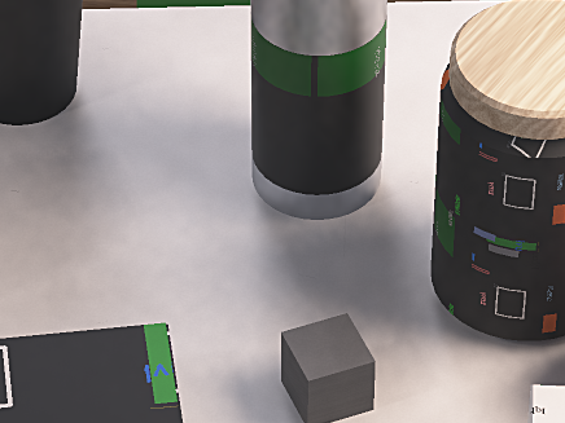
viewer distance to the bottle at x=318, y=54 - 1247 millimetres
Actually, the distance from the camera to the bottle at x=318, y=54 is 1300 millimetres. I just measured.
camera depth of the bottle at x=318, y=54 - 1300 millimetres
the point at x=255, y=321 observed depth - 1323 millimetres
